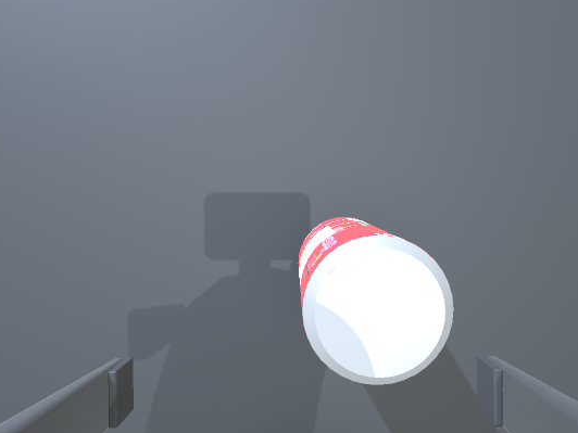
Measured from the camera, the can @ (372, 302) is 18.1 cm away.
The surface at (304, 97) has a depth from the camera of 31 cm.
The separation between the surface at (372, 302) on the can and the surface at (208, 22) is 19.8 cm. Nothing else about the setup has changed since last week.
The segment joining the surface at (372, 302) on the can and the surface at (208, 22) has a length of 19.8 cm.
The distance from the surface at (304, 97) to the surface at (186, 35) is 7.4 cm.
